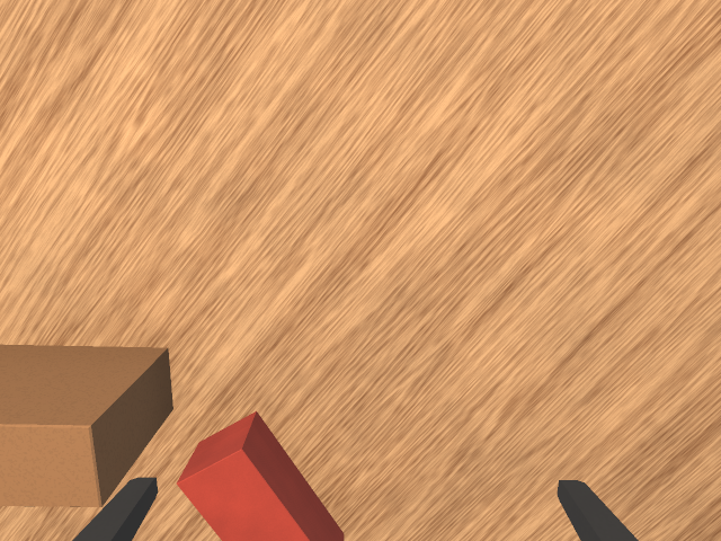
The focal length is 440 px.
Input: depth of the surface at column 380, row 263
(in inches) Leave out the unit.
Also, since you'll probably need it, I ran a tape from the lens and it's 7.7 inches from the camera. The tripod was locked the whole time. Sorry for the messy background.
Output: 7.7
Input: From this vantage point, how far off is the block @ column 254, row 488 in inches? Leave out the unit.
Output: 7.4
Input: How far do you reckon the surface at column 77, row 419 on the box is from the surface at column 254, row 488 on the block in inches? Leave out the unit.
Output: 3
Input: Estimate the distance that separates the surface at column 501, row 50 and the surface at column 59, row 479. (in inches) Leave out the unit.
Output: 8.8
